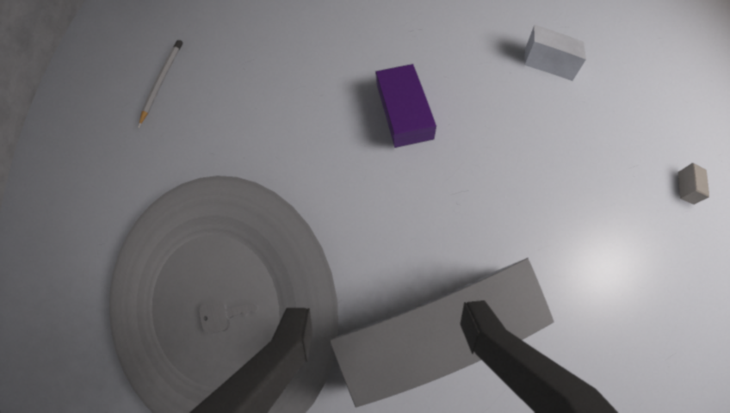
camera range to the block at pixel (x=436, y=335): 162 millimeters
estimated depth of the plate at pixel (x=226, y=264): 237 millimeters
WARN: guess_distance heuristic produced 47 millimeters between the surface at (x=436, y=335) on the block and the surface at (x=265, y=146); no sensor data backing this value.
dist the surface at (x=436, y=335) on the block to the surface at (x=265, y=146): 203 millimeters
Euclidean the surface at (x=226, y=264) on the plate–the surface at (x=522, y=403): 246 millimeters
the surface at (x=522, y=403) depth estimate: 186 millimeters
